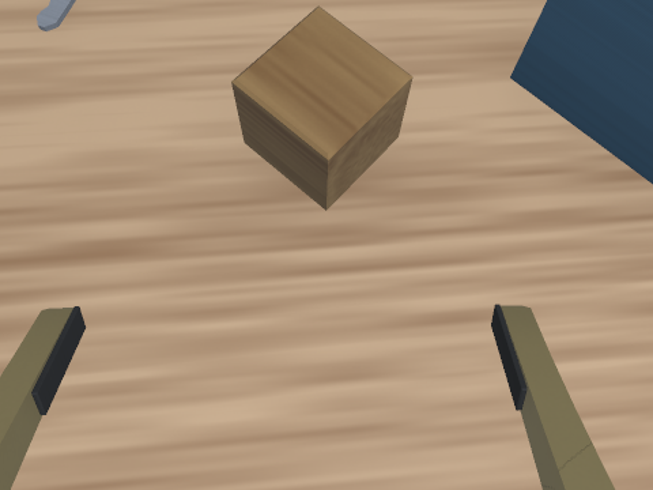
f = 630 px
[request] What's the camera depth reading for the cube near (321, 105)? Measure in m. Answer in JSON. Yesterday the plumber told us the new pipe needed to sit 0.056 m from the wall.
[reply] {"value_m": 0.16}
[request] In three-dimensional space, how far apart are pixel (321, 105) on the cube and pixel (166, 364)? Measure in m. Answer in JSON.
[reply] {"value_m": 0.079}
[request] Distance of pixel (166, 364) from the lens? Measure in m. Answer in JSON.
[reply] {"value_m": 0.171}
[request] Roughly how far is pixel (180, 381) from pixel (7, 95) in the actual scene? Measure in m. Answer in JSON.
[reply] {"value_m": 0.105}
